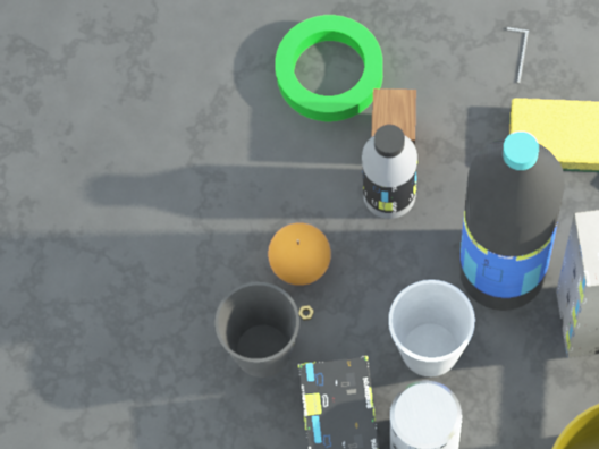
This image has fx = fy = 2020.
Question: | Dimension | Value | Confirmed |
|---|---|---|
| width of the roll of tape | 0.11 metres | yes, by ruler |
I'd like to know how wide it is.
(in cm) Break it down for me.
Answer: Physical span = 11.0 cm, as given
Answer: 11.0 cm
